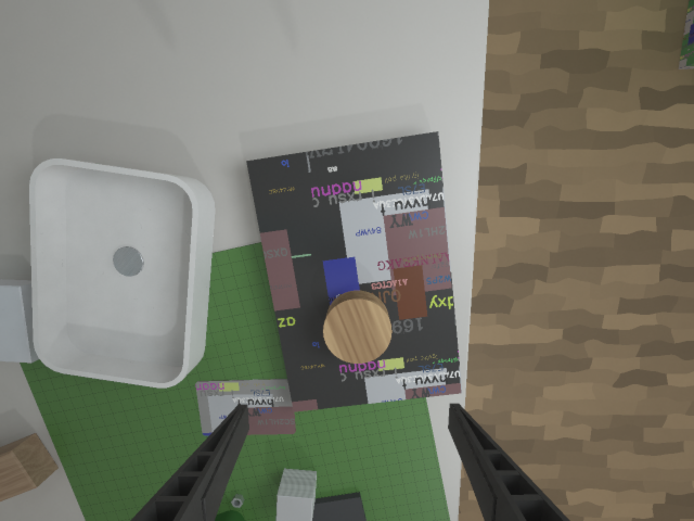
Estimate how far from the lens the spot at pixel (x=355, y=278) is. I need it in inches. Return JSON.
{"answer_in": 10.5}

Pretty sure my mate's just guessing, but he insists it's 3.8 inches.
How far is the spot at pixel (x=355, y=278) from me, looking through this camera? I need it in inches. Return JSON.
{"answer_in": 10.5}

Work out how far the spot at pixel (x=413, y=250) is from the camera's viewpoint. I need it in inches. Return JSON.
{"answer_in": 10.3}

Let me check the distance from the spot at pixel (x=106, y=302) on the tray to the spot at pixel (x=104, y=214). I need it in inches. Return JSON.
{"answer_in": 2.9}

